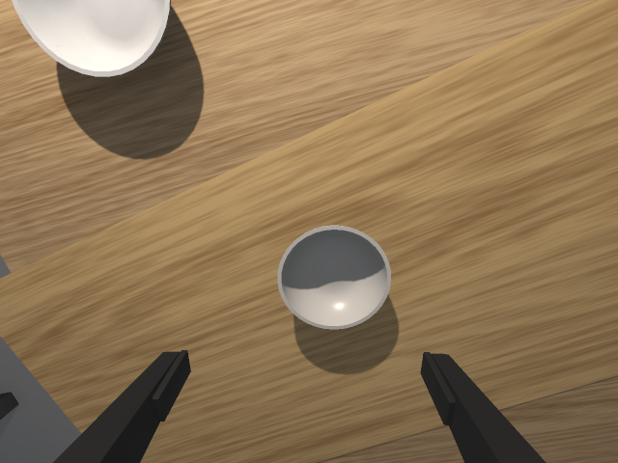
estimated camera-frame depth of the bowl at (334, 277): 24.1 centimeters
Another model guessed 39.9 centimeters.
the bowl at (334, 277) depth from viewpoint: 24.1 centimeters
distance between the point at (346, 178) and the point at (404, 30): 10.6 centimeters
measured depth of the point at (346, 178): 22.2 centimeters
